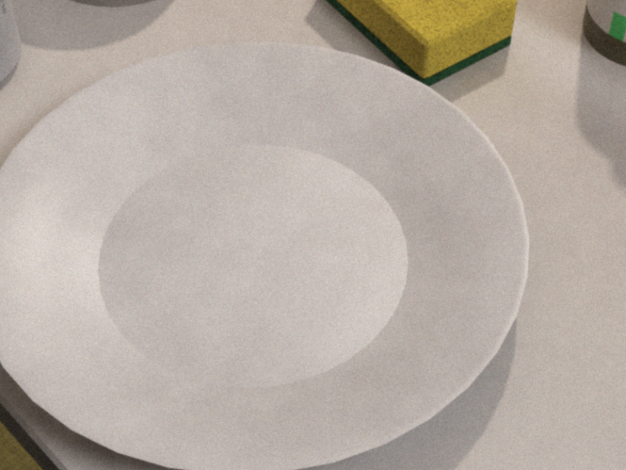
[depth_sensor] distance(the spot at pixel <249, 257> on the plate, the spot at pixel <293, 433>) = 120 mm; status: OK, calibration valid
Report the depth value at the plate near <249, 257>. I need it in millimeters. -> 662 mm
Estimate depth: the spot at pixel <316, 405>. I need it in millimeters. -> 595 mm
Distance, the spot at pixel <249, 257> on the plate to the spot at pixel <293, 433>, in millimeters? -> 120 mm
